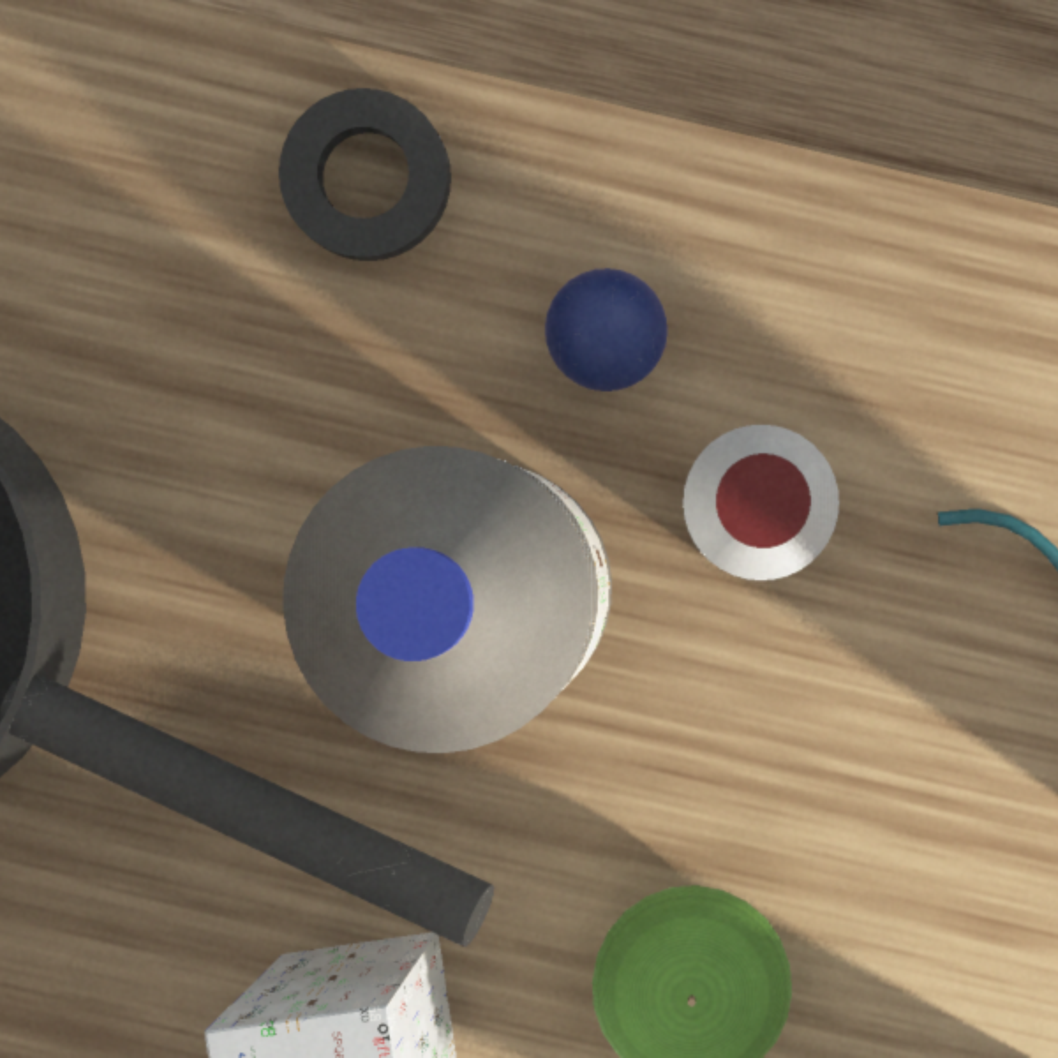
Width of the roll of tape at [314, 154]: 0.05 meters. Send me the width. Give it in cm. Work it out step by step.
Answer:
Physical size ≈ 5.0 cm (your figure)
There's nothing to calculate: the width is 5.0 cm.
